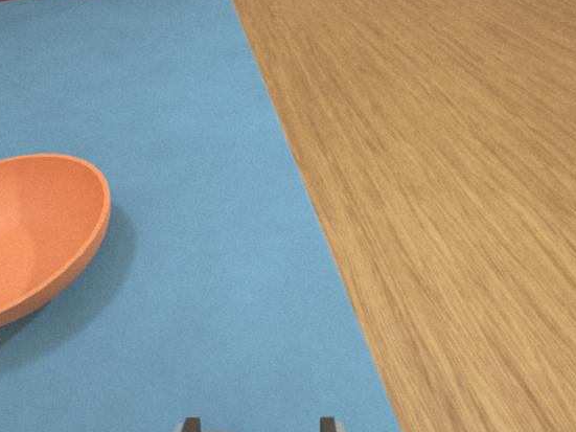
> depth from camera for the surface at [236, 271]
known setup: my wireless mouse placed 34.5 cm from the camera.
Its depth is about 22.1 cm.
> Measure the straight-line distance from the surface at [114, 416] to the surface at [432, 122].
I'd say 174.8 cm.
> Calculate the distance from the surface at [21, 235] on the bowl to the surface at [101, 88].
The distance is about 20.3 cm.
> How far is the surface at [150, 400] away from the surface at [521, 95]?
Approximately 208.2 cm.
